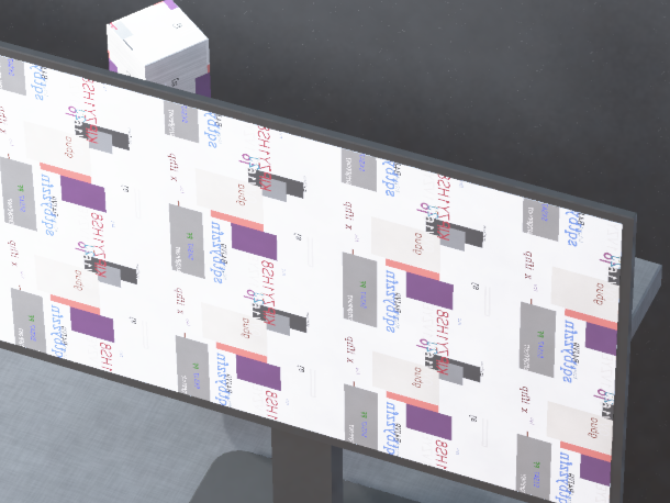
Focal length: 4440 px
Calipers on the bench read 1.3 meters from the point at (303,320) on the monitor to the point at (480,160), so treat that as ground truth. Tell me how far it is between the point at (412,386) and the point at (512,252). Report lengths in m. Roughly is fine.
It comes to 0.3 meters.
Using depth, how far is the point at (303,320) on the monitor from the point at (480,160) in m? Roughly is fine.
No need to estimate: it's 1.3 meters.
